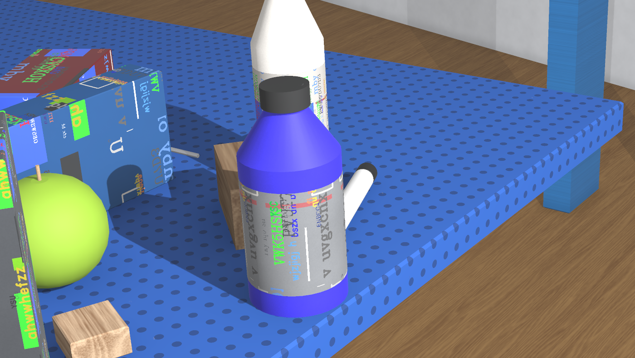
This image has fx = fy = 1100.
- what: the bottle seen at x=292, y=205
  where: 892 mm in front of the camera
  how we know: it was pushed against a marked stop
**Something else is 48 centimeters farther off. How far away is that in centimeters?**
137.2

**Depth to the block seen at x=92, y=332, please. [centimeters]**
88

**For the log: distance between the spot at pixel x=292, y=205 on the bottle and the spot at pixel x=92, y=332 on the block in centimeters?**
19

